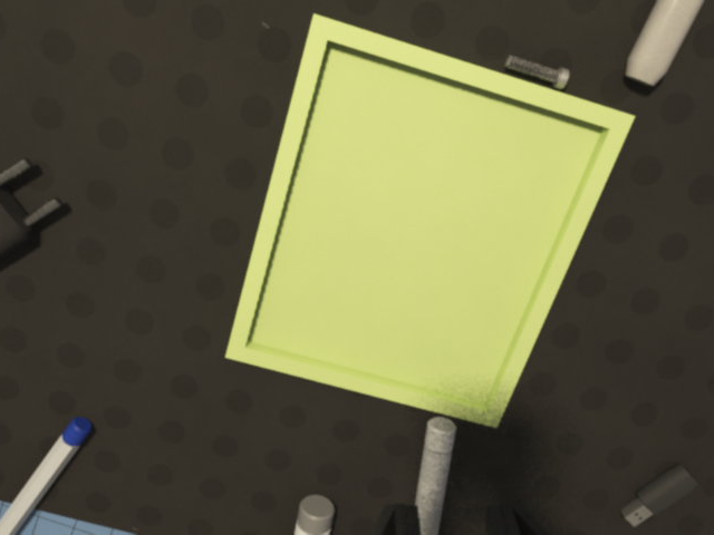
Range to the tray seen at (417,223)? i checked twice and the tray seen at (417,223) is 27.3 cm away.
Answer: The depth is 27.3 cm.
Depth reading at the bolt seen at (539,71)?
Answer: The depth is 24.9 cm.
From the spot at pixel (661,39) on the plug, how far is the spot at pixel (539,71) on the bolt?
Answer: Straight line: 4.4 cm.
